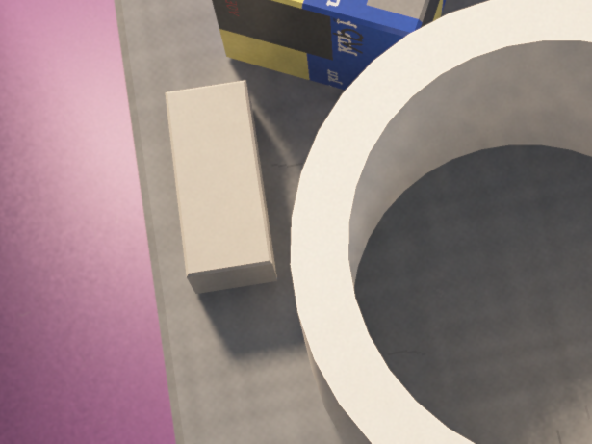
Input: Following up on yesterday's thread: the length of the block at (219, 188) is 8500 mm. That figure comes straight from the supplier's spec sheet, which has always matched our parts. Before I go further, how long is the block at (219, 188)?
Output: It looks closer to 43 mm, so I'd double-check that 8500 mm.
